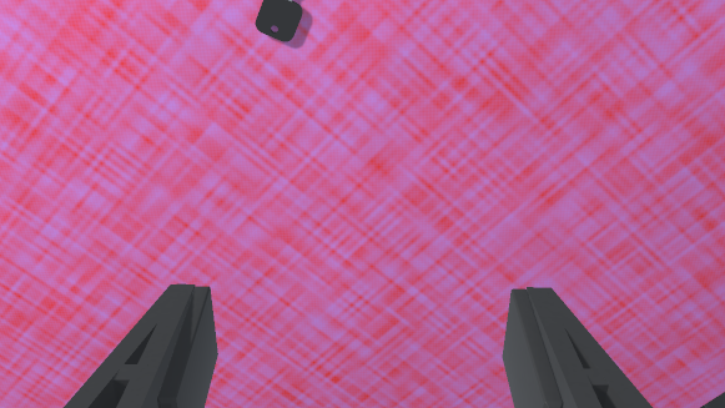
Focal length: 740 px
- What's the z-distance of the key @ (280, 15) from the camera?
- That's 14.4 in.
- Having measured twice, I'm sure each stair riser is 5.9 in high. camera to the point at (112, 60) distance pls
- Approximately 14.9 in.
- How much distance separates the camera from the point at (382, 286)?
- Maybe 17.6 in.
